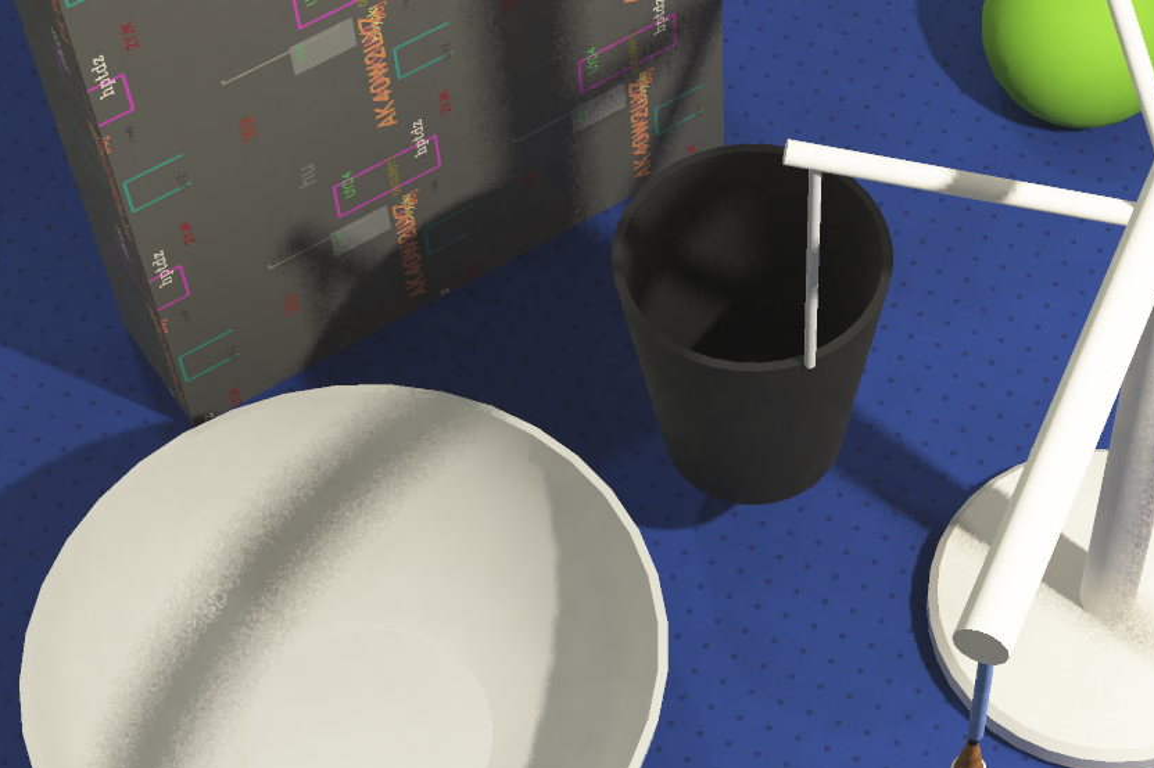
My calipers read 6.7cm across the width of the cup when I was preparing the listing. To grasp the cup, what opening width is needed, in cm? 6.7 cm
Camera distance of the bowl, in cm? 78.3 cm from the camera.
